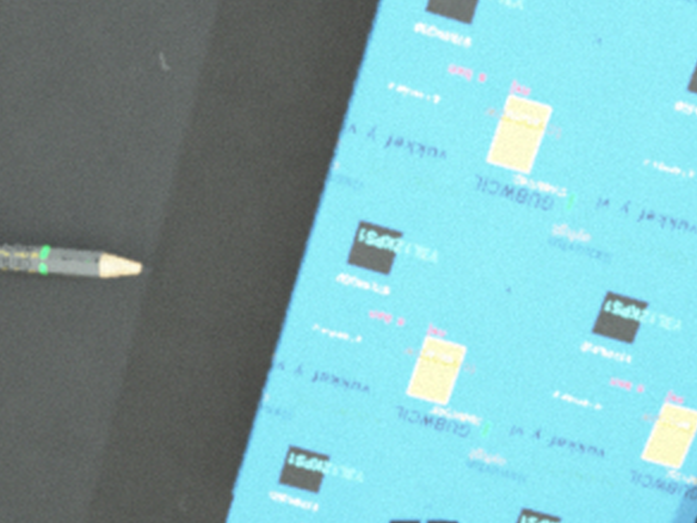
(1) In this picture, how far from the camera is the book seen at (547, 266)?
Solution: ~0.239 meters.
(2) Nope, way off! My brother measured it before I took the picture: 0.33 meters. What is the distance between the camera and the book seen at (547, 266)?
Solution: 0.33 meters.
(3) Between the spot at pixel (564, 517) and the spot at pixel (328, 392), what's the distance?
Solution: ~0.106 meters.
